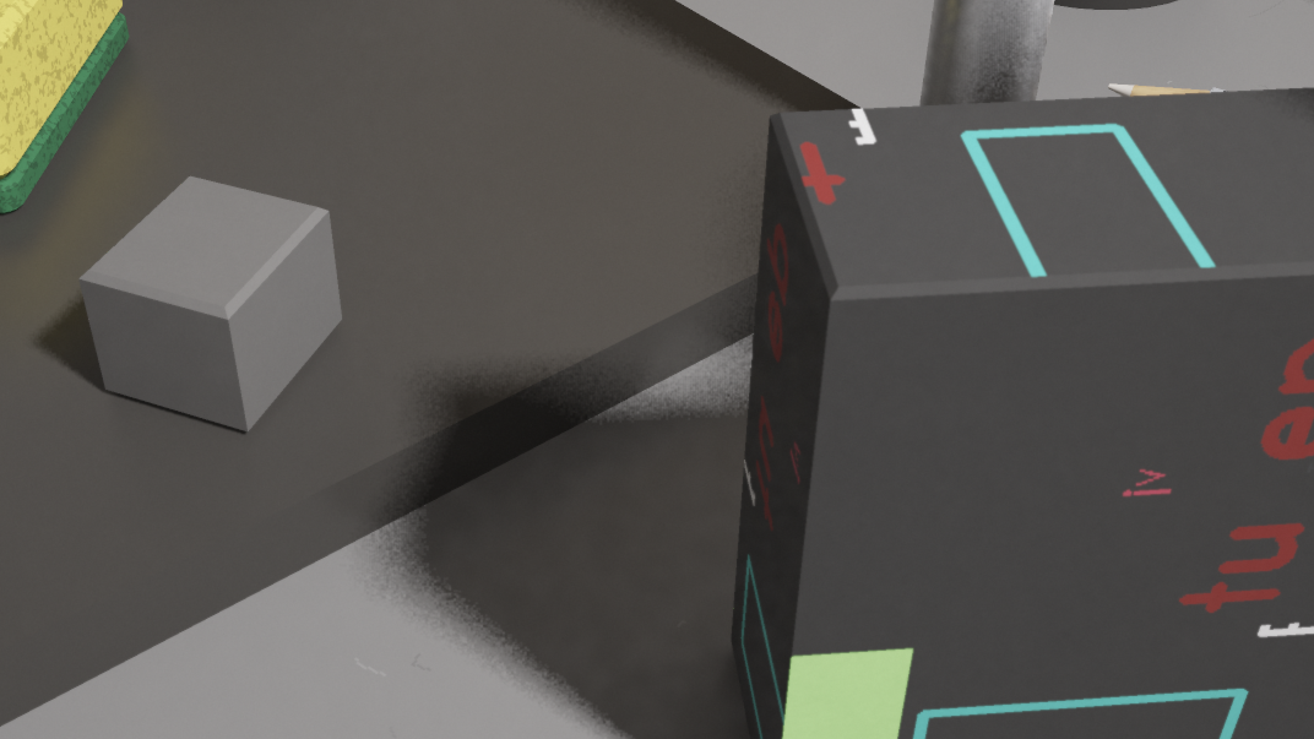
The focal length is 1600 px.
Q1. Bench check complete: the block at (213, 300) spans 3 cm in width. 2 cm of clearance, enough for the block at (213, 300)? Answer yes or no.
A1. no

